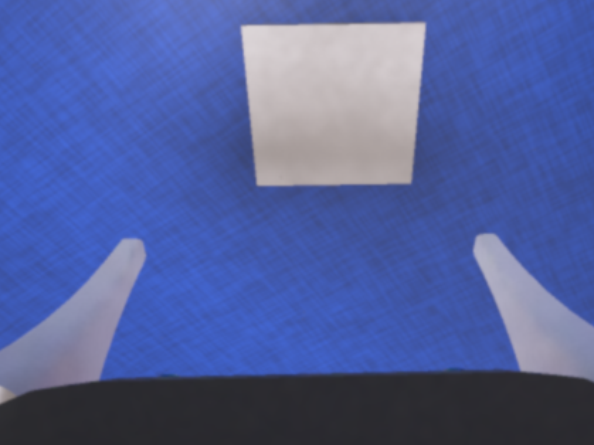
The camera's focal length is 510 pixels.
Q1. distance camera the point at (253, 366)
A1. 0.287 m

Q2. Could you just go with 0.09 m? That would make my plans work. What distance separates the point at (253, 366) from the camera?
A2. 0.287 m

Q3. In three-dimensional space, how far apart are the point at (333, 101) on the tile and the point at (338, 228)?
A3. 0.063 m

